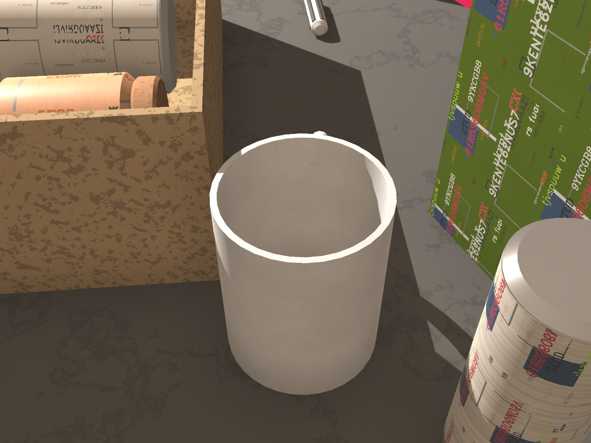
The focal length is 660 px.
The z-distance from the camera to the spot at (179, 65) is 53.2 cm.
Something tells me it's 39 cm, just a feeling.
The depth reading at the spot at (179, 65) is 53.2 cm.
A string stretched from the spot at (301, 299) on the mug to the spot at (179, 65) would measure 31.8 cm.
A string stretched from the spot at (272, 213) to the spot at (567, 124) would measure 14.7 cm.
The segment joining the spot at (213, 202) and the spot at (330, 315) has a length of 7 cm.
